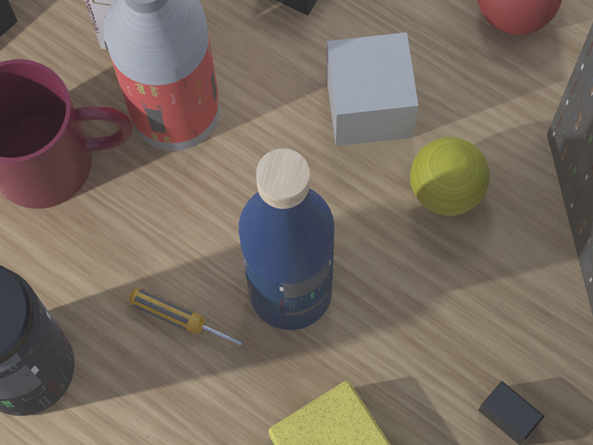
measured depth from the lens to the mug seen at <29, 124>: 39.9 inches
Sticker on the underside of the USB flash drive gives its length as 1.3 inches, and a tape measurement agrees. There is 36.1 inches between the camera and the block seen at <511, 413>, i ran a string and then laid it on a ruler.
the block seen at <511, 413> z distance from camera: 36.1 inches
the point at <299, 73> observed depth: 40.5 inches
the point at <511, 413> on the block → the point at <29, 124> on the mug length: 16.3 inches
